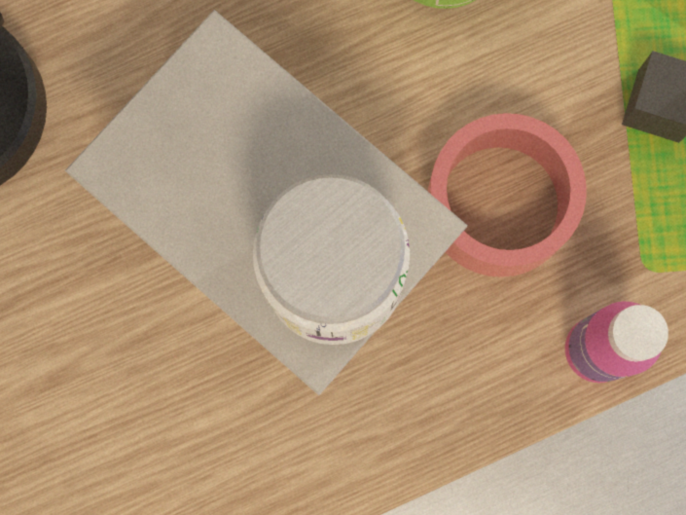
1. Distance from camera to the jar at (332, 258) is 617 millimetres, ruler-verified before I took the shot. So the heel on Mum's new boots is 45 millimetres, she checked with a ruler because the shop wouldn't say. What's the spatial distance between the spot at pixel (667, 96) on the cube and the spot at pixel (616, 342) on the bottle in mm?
210 millimetres
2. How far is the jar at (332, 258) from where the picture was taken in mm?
617 millimetres
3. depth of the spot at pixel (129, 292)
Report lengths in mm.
897 millimetres
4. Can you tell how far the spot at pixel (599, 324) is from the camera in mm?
787 millimetres
